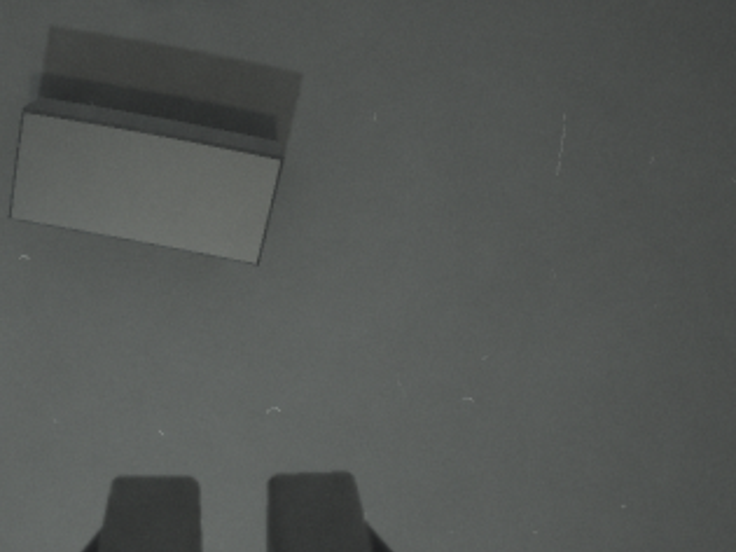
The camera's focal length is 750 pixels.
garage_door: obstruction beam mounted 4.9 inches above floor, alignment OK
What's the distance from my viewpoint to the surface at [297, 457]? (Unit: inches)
12.3 inches, roughly.
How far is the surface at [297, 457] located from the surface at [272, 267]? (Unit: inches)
Roughly 3.4 inches in a straight line.
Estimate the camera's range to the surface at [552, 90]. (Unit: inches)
Depth: 10.9 inches.
